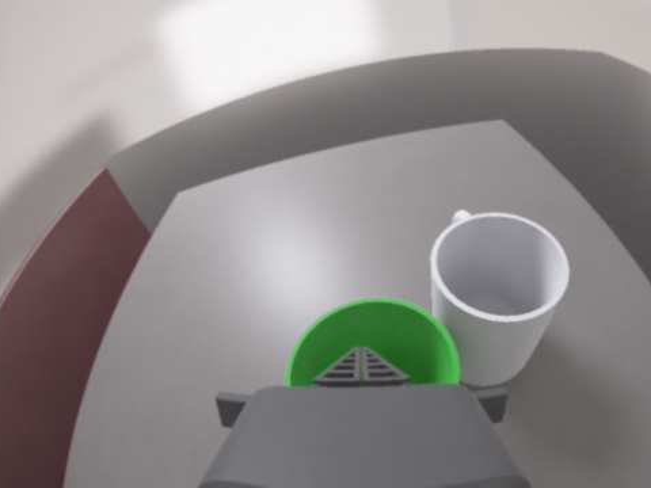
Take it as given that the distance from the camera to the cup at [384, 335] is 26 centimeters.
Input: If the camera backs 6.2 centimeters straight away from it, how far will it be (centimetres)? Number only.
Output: 32.2
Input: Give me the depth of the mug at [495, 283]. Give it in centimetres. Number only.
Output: 29.3
